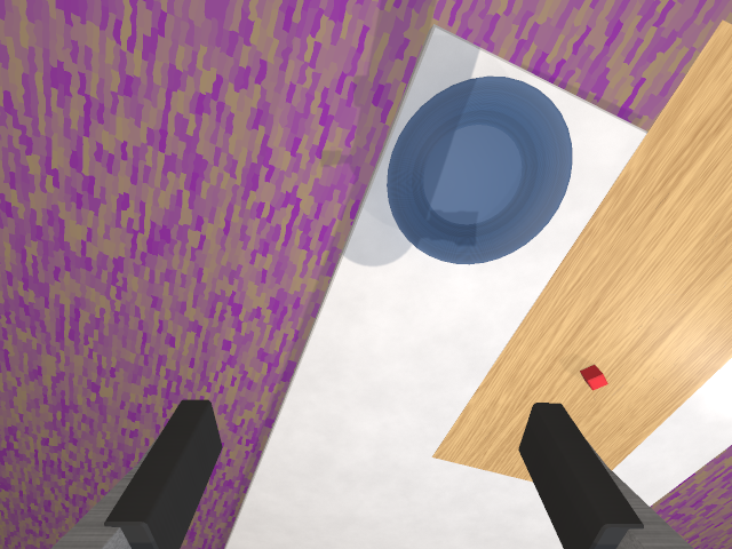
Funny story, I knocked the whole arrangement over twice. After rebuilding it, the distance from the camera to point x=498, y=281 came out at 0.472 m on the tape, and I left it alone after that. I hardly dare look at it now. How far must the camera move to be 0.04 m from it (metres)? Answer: 0.432 m
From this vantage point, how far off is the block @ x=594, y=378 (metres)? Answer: 0.517 m
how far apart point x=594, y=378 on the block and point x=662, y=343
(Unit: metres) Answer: 0.118 m
